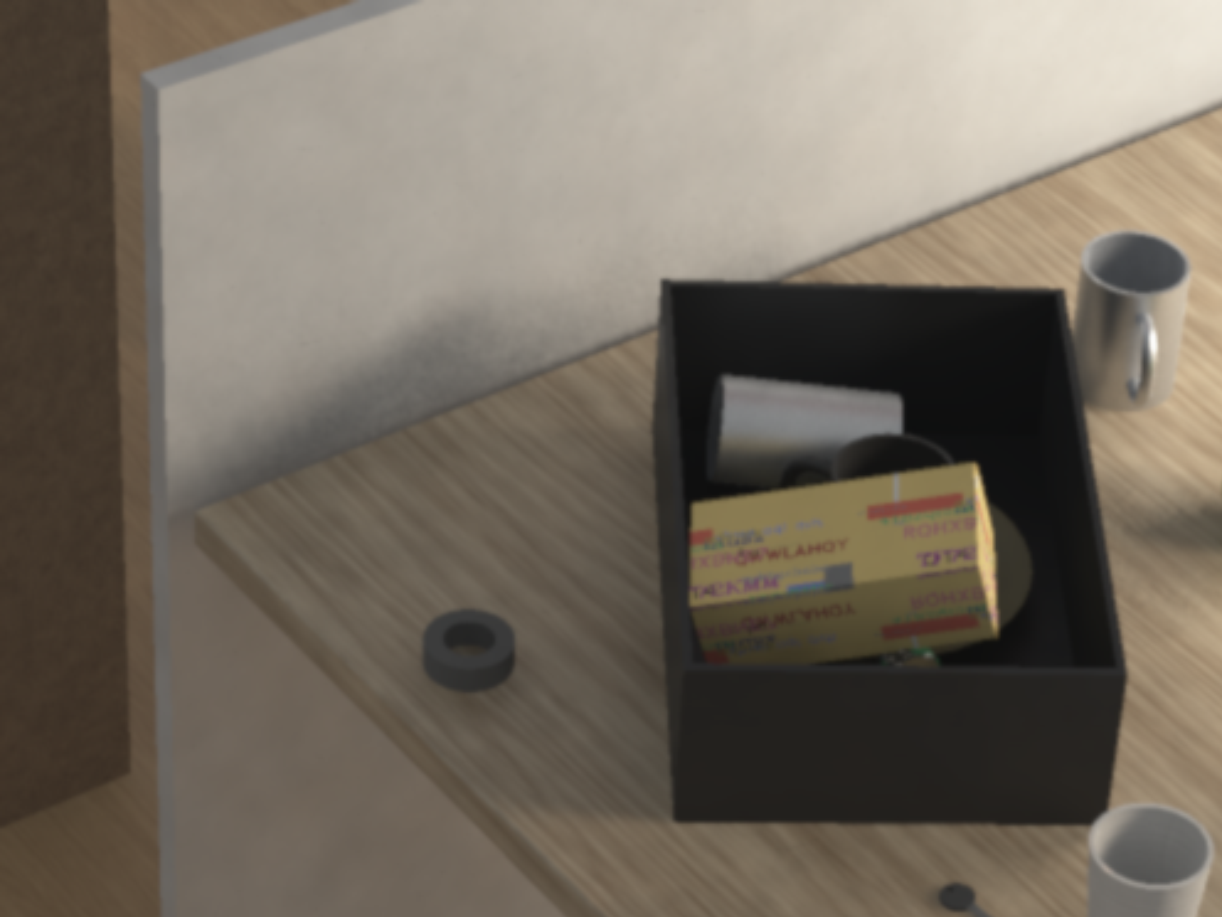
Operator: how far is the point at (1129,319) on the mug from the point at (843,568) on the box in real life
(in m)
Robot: 0.4 m.
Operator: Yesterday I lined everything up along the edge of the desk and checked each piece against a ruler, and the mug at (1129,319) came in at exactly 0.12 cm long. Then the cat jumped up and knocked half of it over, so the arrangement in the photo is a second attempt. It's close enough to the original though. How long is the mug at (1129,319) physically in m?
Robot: That 0.12 cm doesn't fit this picture. I'd estimate 0.12 m.
